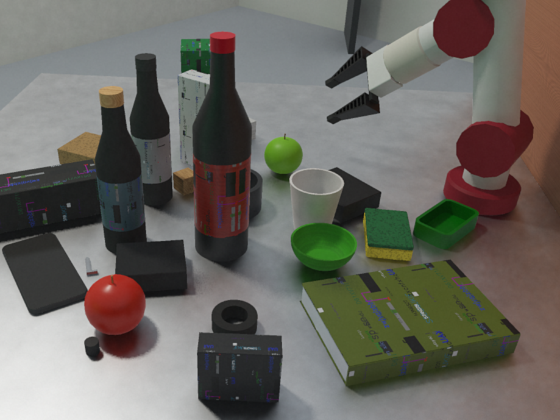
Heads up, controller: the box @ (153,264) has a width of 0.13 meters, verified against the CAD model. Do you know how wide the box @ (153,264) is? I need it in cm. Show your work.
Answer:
Physical size ≈ 13.0 cm (your figure)
No estimate is needed, so the answer is 13.0 cm.
